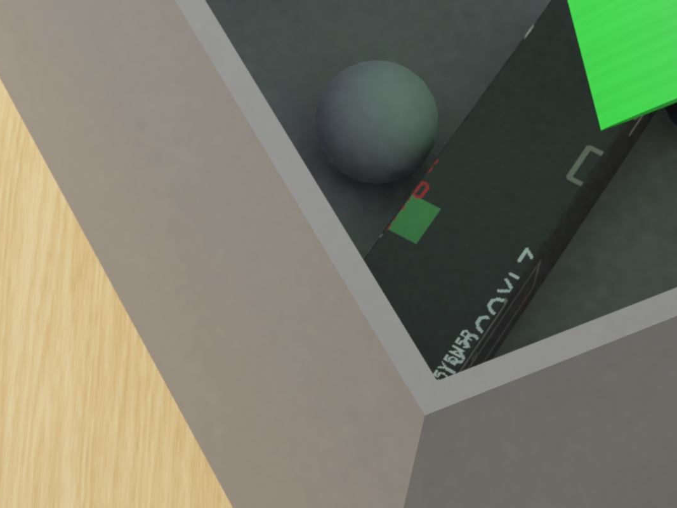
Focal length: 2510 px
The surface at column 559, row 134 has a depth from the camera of 798 mm.
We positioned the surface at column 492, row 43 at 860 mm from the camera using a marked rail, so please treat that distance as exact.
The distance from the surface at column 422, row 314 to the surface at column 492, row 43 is 144 mm.
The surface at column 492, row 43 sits 860 mm from the camera.
